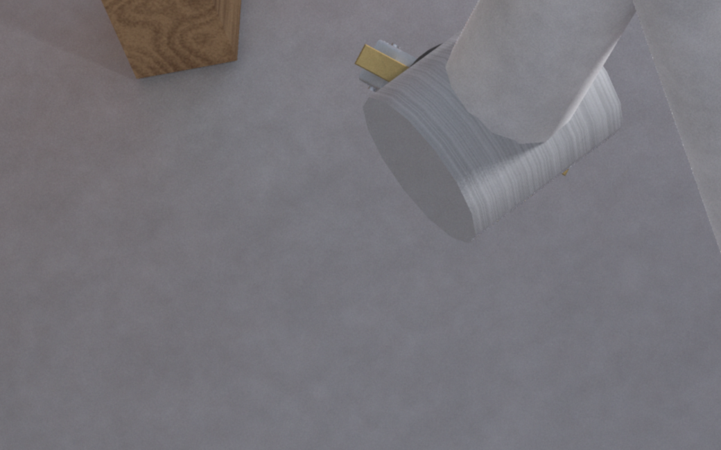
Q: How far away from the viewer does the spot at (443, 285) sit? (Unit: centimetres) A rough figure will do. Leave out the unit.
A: 299
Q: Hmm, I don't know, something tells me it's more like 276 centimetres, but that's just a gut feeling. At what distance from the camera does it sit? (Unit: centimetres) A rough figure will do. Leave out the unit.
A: 299
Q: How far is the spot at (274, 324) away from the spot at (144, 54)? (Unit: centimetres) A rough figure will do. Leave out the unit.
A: 37
